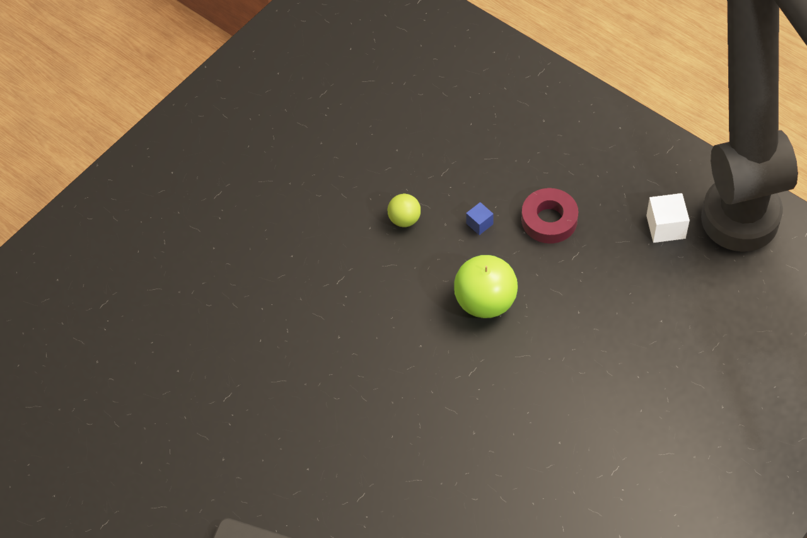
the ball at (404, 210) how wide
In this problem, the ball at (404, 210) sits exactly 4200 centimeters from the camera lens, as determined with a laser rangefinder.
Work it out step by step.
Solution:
4200 centimeters can't be right, so I'll go by the picture.
Distance ≈ 191.7 cm
Edge pixels: (388, 210), (420, 210)
Size in the image = 420 − 388 = 32 px
Focal length ≈ 1610 px
Actual size = distance × size in the image ÷ focal length = 191.7 × 32 ÷ 1610 = 3.8 cm
